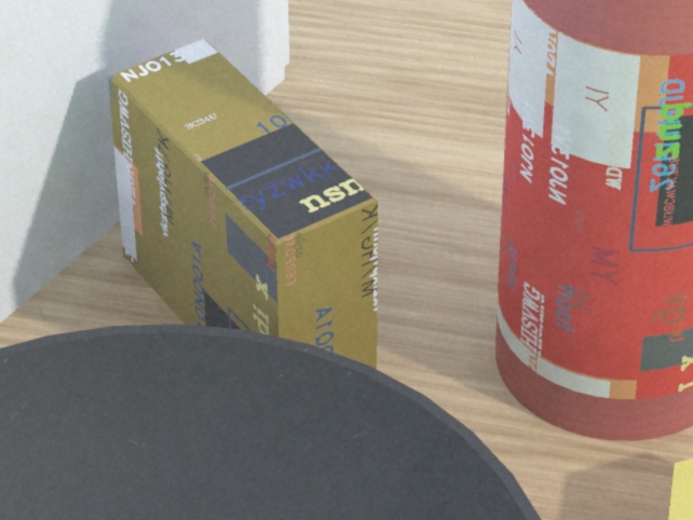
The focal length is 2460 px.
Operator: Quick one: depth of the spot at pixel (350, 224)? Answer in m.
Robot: That's 0.601 metres.
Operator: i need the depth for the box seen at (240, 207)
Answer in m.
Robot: I'd say 0.599 metres.
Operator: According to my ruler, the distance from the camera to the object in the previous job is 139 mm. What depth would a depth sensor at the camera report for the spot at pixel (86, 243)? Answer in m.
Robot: About 0.684 metres from the camera.
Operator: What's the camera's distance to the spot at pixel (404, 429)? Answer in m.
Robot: Its depth is about 0.579 metres.
